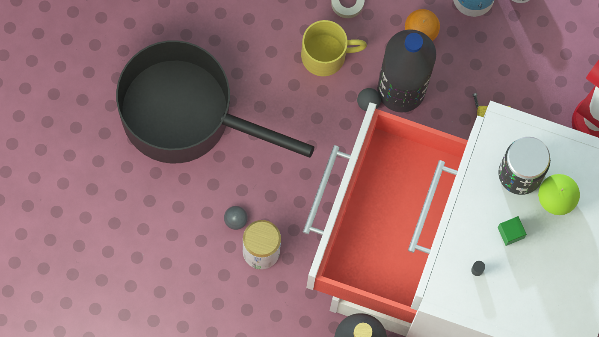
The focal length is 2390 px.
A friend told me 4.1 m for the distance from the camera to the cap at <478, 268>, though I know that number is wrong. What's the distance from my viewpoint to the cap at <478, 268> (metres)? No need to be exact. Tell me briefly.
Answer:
About 3.8 m from the camera.
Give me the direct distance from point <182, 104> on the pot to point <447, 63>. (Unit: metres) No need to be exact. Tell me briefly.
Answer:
Estimated: 0.5 m.
